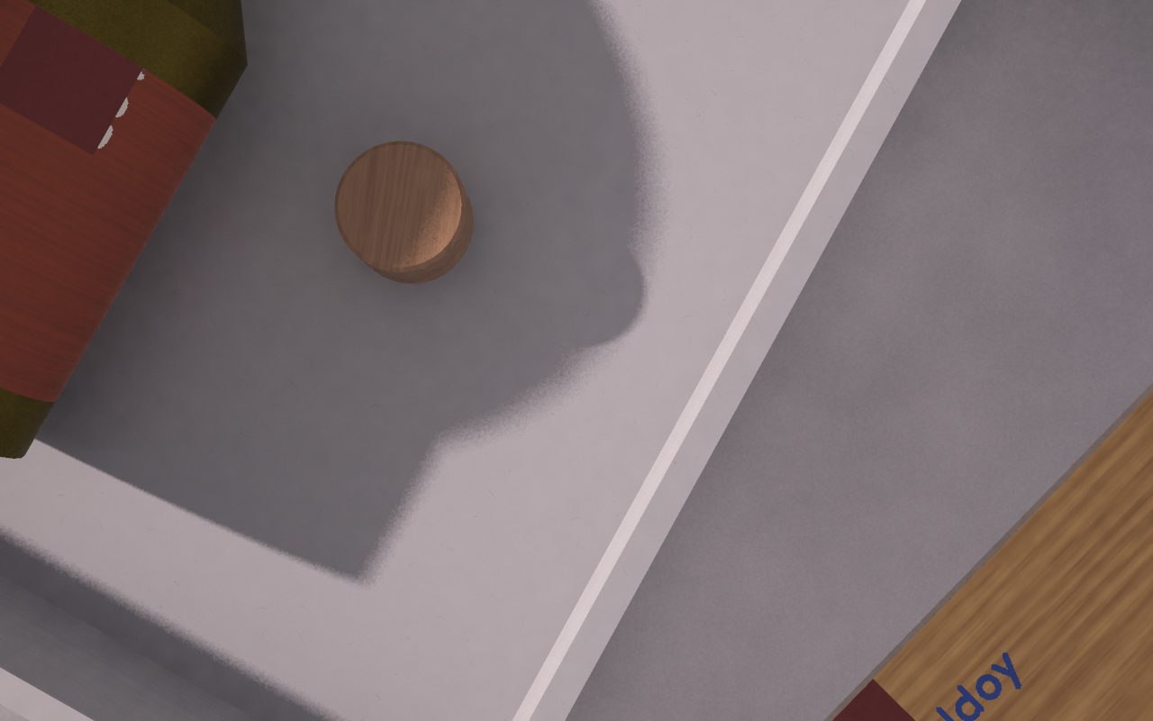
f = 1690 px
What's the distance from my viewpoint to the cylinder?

397 mm

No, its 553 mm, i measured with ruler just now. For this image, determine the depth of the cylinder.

553 mm

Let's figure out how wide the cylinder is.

43 mm

